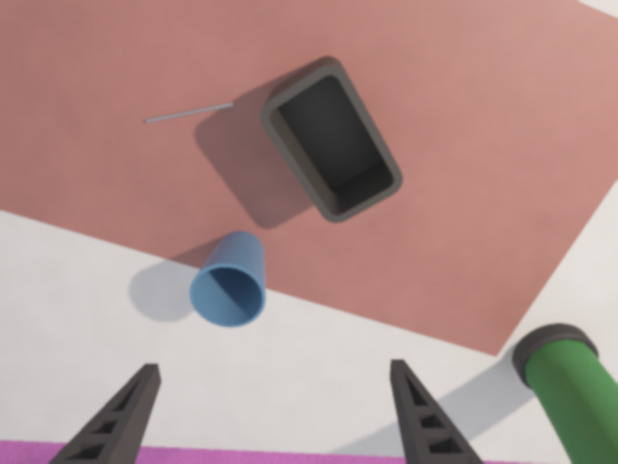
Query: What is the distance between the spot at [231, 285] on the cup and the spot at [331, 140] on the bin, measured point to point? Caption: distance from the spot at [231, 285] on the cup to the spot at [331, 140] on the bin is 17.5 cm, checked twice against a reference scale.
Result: 17.5 cm
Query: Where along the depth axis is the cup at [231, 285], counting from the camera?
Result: 46.2 cm
